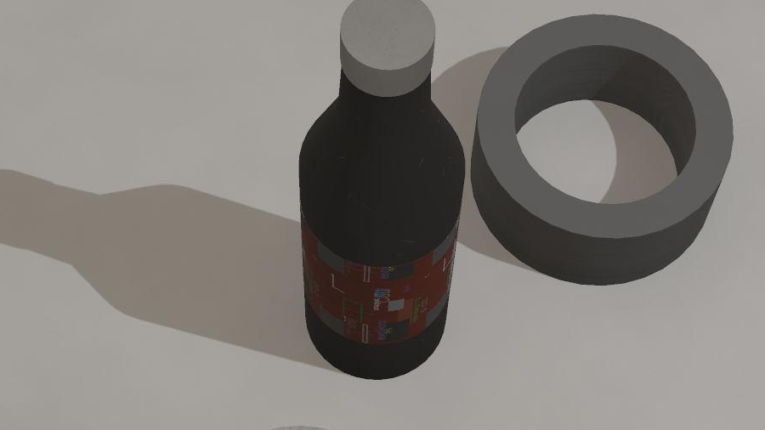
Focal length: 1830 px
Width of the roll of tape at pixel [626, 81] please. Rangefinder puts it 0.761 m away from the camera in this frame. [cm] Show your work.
Depth = 76.1 cm (from the question)
Edges: (475, 125), (723, 174)
Size in pixels = sqrt((723 - 475)^2 + (174 - 125)^2) = 253 px
Actual size = depth * size in pixels / focal length = 76.1 * 253 / 1830 = 10.5 cm
